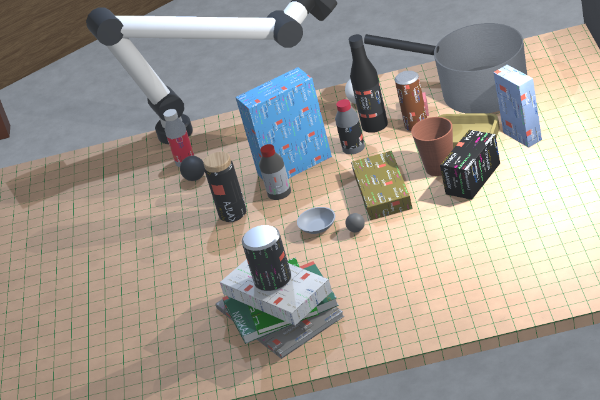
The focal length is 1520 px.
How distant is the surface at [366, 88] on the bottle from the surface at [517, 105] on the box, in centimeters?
35 cm
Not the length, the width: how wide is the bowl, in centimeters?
8 cm
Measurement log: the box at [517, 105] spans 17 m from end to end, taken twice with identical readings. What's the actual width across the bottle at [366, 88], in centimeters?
6 cm
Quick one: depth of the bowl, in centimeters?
318 cm
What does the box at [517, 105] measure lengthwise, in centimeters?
I think there's been a mix-up: it looks like 17 cm, not 17 m.
